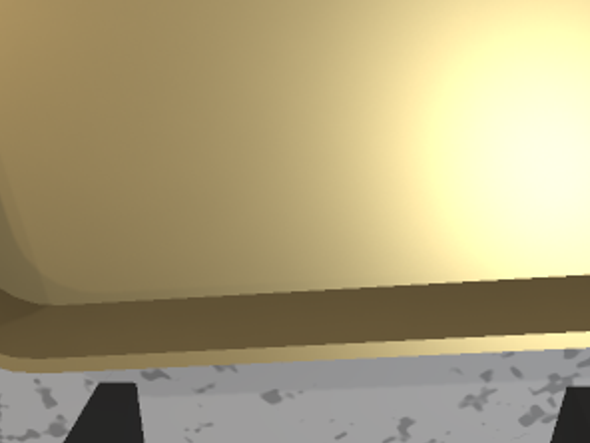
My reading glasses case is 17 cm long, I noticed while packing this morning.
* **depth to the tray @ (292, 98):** 18 cm
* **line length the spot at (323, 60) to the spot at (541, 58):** 5 cm
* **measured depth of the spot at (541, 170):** 19 cm
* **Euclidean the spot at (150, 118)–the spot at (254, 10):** 3 cm
